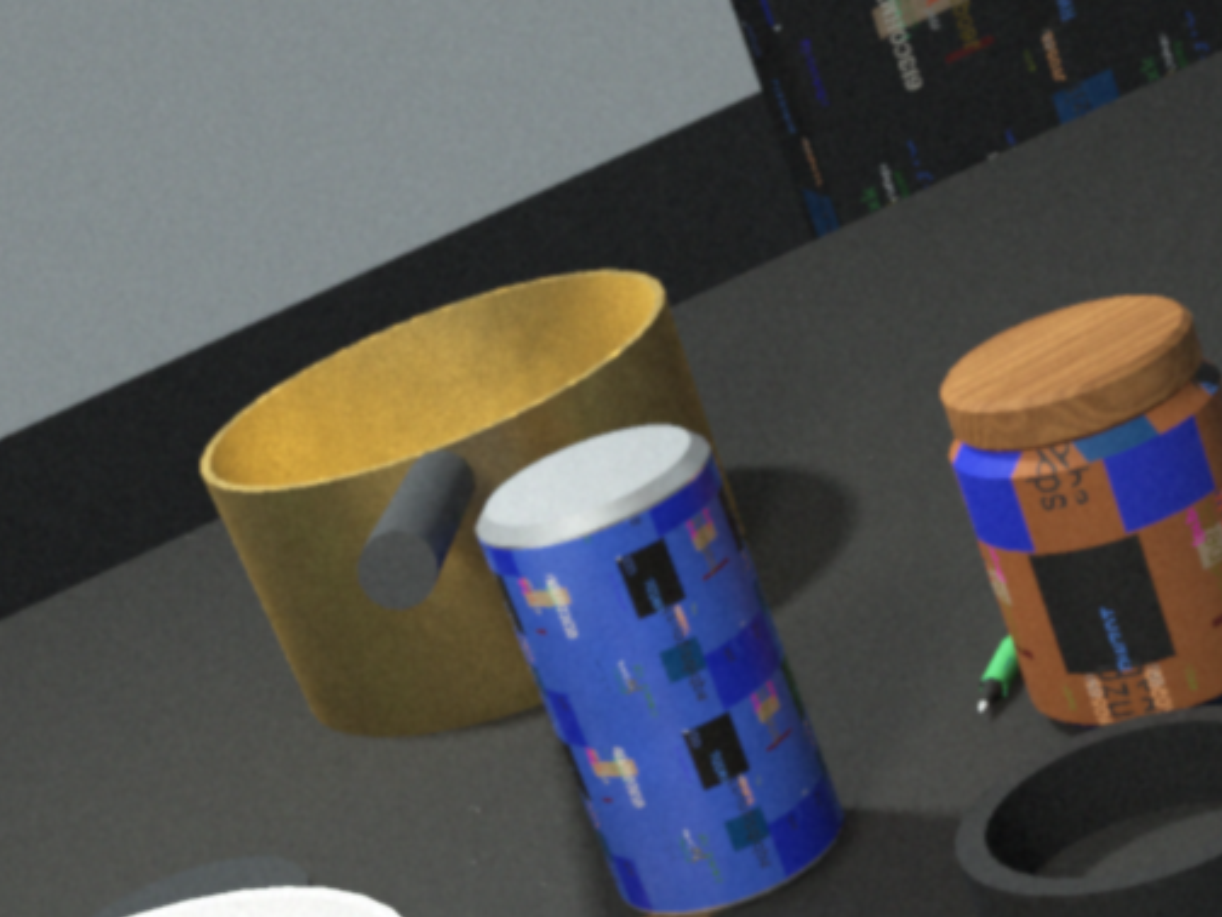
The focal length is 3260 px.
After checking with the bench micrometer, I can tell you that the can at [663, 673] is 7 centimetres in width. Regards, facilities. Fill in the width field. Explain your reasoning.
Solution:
Actual span ≈ 7.0 cm (as stated)
No estimate is needed, so the answer is 7.0 cm.
